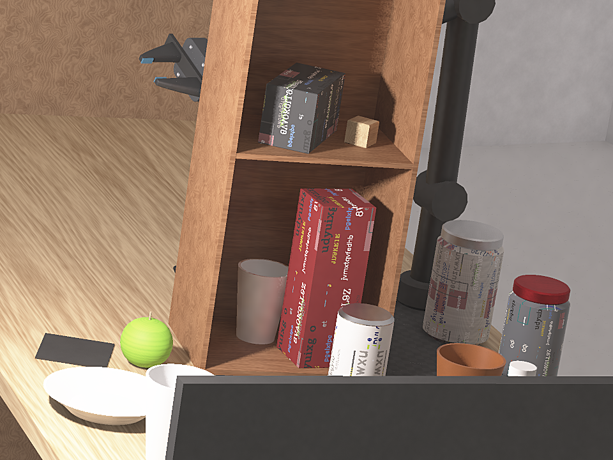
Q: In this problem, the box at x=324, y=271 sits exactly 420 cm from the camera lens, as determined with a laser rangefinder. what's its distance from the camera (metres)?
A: 4.2 m.
